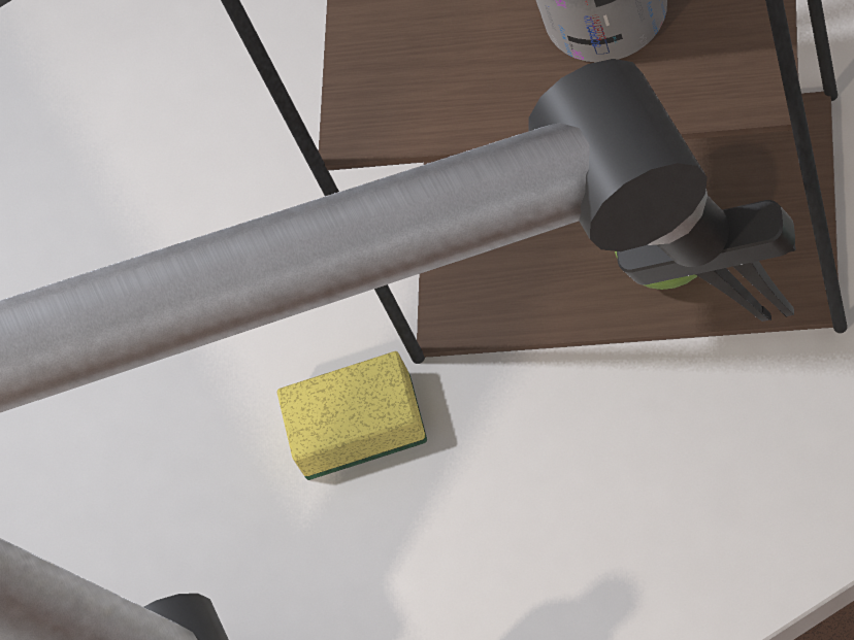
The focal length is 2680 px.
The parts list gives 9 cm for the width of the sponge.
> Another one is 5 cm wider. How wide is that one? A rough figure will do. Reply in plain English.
That comes to 14 cm.
